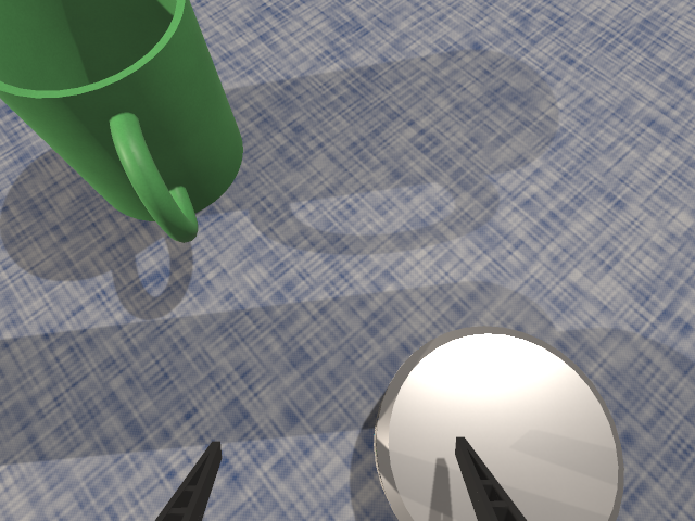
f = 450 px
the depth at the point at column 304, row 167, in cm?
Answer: 23.9 cm.
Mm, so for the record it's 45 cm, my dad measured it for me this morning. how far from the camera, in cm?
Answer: Depth: 45 cm.
